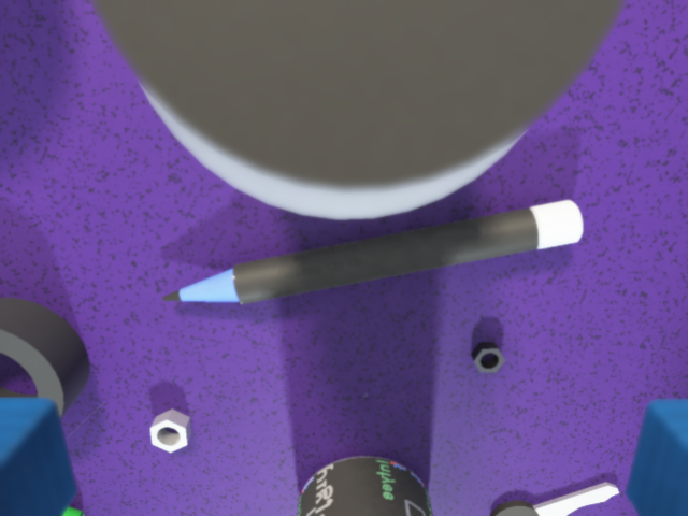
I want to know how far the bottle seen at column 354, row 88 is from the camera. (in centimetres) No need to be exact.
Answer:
3 centimetres
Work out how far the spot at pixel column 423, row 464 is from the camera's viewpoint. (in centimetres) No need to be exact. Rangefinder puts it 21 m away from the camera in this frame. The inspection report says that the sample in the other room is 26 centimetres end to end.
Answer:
It looks closer to 21 centimetres, so I'd double-check that 21 m.
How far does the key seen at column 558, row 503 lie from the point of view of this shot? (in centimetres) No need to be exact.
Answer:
21 centimetres
